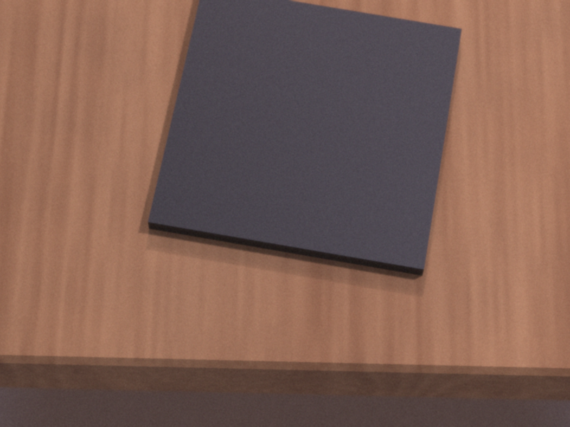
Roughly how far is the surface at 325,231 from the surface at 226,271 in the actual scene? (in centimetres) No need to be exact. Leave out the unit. 3
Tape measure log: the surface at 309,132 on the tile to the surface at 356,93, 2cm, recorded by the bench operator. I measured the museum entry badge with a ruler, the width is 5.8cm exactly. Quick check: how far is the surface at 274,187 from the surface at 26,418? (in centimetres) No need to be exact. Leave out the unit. 86
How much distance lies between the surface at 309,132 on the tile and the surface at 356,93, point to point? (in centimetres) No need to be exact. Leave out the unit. 2
